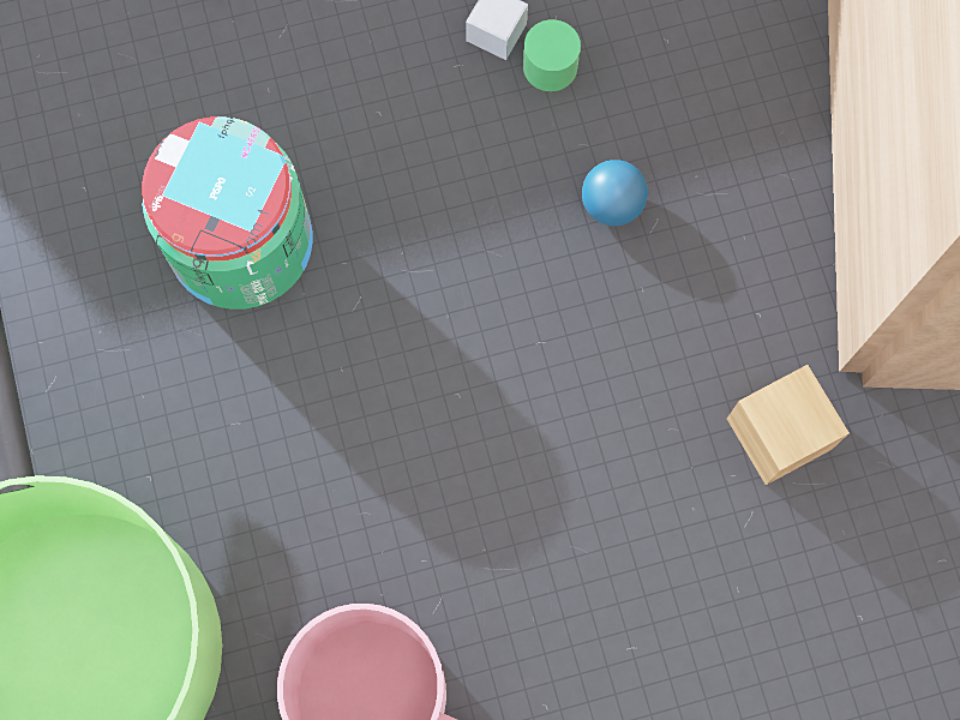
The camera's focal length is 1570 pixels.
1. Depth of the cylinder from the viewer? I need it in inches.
38 in
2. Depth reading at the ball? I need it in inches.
36.7 in
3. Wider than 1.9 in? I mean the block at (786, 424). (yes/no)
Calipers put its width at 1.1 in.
no
